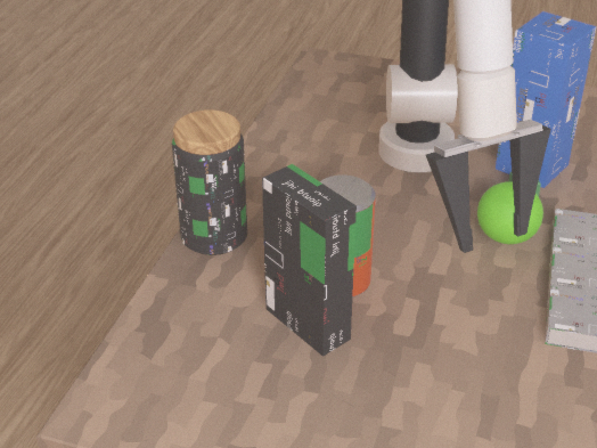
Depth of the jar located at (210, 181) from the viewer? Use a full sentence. The jar located at (210, 181) is at a depth of 39.6 inches.
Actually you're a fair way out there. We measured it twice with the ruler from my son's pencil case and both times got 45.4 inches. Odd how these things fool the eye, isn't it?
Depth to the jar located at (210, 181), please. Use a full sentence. The distance between the lens and the jar located at (210, 181) is 45.4 inches.
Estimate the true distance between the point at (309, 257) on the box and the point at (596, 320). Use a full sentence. Measured in 3D, the distance from the point at (309, 257) on the box to the point at (596, 320) is 13.7 inches.
